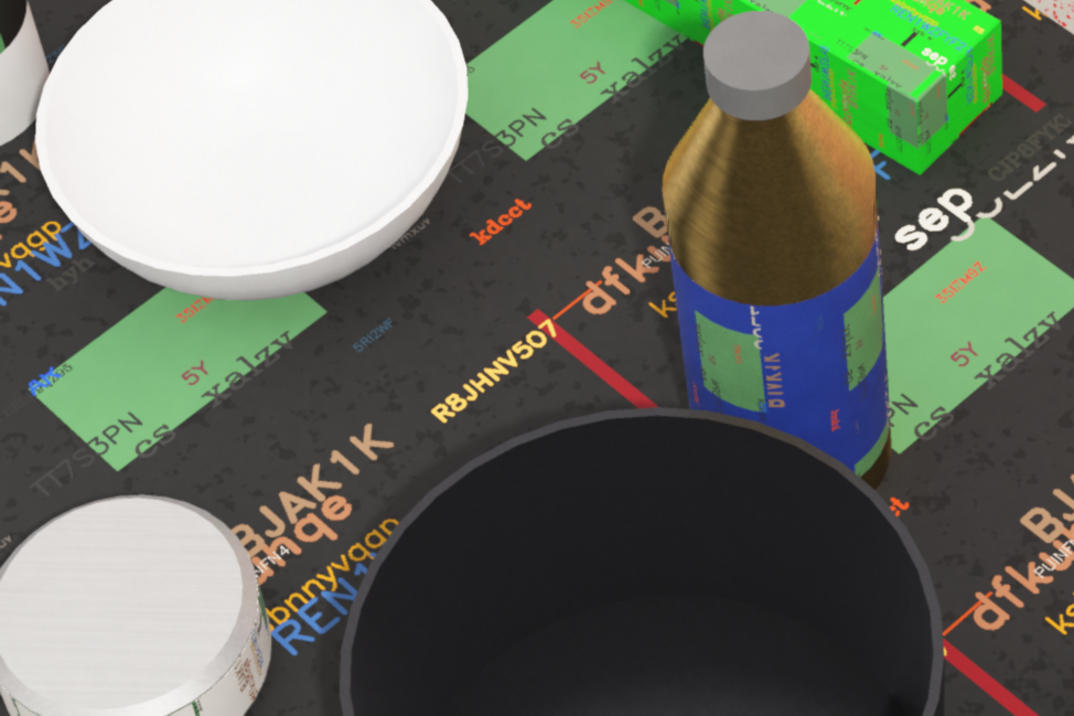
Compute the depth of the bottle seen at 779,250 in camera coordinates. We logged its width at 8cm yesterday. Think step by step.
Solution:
Physical size = 8.0 cm, as given
Edges: (671, 259), (879, 246)
Size in pixels = √((879 - 671)² + (259 - 246)²) = 208 px
Focal length ≈ 3860 px
Depth = focal length × physical size / size in pixels = 3860 × 8.0 / 208 = 148.5 cm
